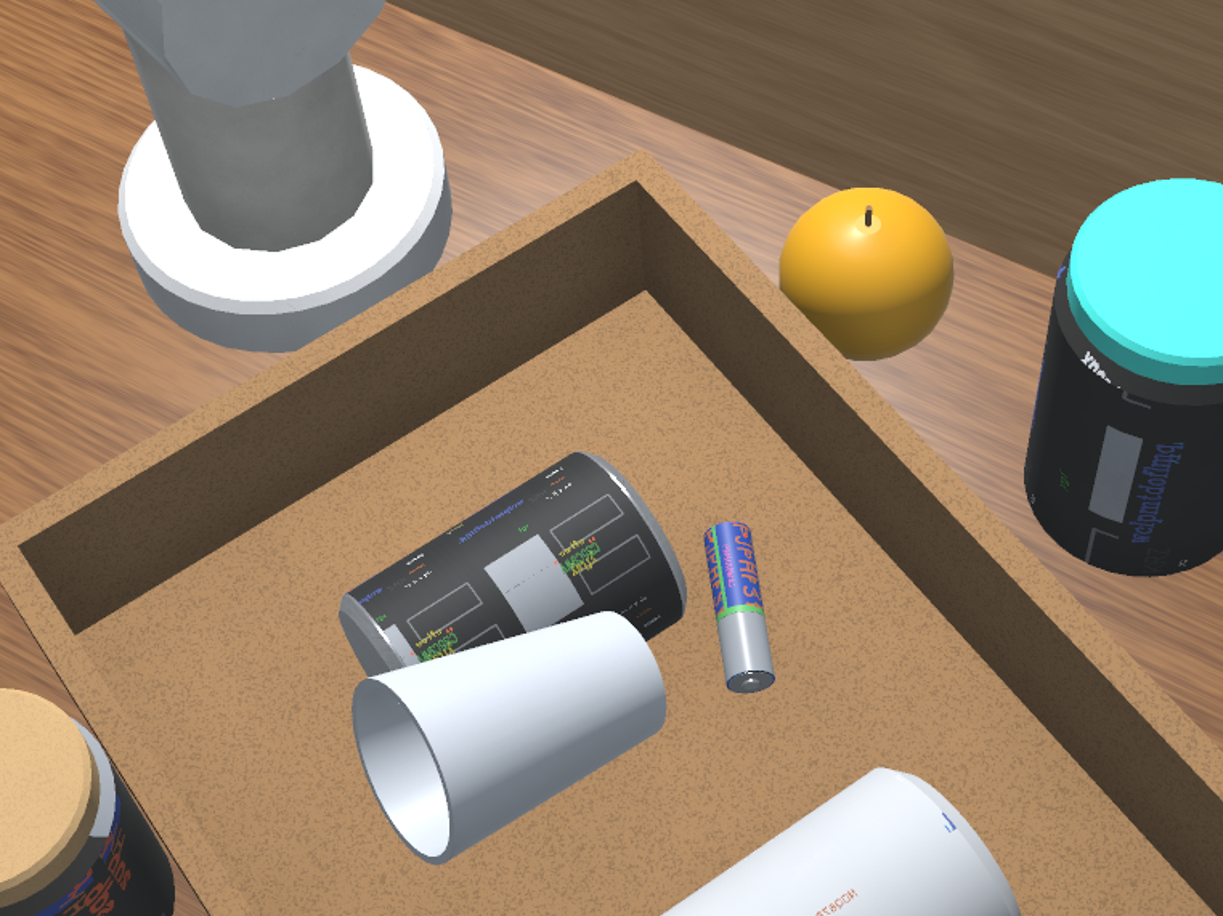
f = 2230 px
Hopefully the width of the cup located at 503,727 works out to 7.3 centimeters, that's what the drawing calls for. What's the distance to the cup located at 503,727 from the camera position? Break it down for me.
True size ≈ 5.6 cm
Edge pixels: (489, 643), (536, 806)
Size in the image = √((536 − 489)² + (806 − 643)²) = 170 px
Depth = focal length × true size ÷ size in the image = 2230 × 5.6 ÷ 170 = 73.5 cm
